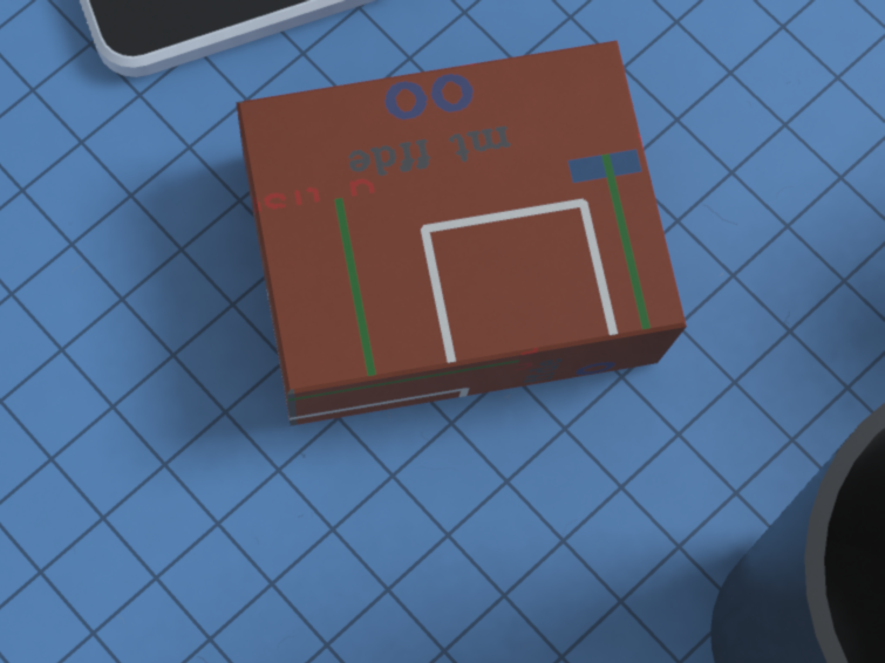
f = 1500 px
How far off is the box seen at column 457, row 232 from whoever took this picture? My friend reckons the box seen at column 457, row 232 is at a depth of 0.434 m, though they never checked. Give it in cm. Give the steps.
Real size: about 8.5 cm
Edge pixels: (262, 264), (654, 197)
Size in the image = sqrt((654 - 262)^2 + (264 - 197)^2) = 398 px
Distance = focal length * real size / size in the image = 1500 * 8.5 / 398 = 32.0 cm
